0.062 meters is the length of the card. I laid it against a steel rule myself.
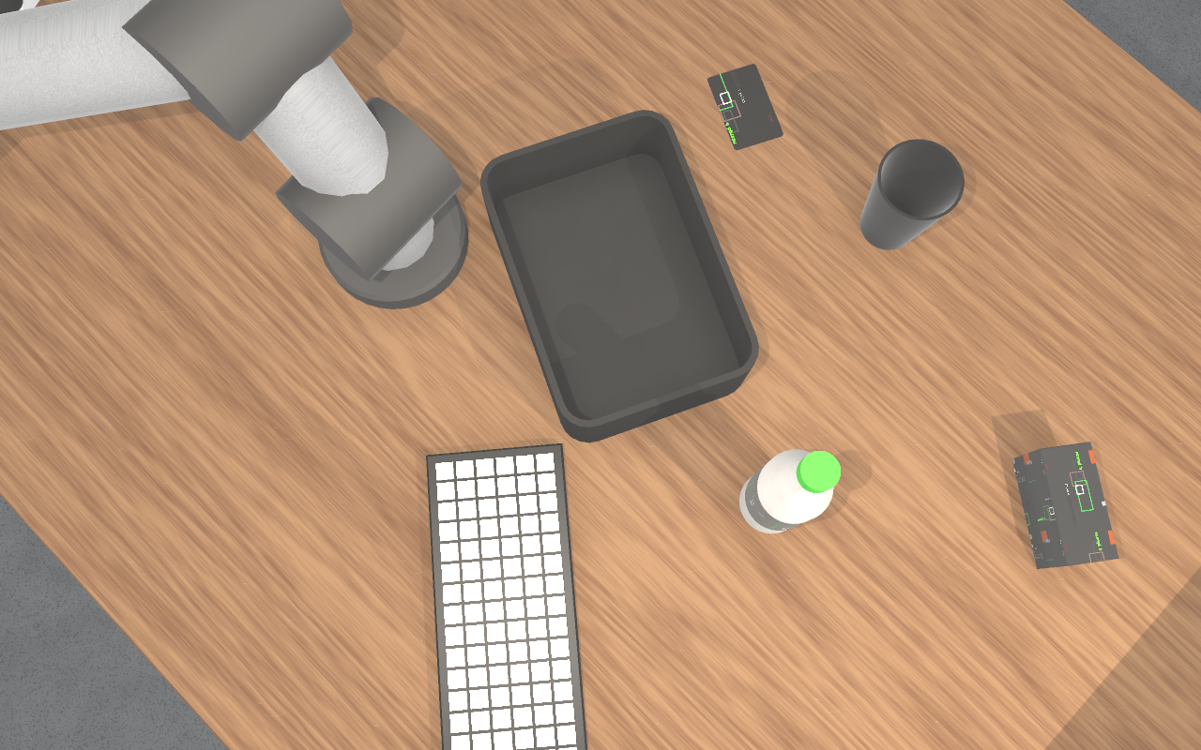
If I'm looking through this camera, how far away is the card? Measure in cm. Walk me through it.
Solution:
True size = 6.2 cm (from the question)
Edges: (731, 70), (759, 142)
Size in the image = sqrt((759 - 731)^2 + (142 - 70)^2) = 77 px
Focal length ≈ 1070 px
Depth = focal length * true size / size in the image = 1070 * 6.2 / 77 = 86.2 cm
